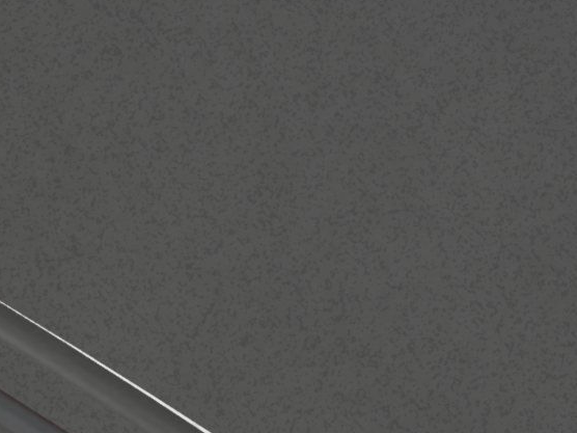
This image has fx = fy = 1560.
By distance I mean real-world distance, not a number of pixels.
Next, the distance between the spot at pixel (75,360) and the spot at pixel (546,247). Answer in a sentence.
Between the spot at pixel (75,360) and the spot at pixel (546,247), the distance is 20.5 centimeters.
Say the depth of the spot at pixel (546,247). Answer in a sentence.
The z-distance from the camera to the spot at pixel (546,247) is 50.8 centimeters.
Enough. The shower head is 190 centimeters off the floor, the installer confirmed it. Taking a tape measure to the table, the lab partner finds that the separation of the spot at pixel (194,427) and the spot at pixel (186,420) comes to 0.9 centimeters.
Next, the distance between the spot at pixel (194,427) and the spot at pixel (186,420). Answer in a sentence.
Measured in 3D, the distance from the spot at pixel (194,427) to the spot at pixel (186,420) is 0.9 centimeters.
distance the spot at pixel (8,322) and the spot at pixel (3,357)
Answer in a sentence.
The Euclidean distance from the spot at pixel (8,322) to the spot at pixel (3,357) measures 16.8 centimeters.
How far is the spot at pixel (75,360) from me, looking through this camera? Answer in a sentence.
Relative to the camera, the spot at pixel (75,360) sits at a depth of 37 centimeters.
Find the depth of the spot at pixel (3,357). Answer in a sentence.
Measured from the camera, the spot at pixel (3,357) is 53.1 centimeters away.
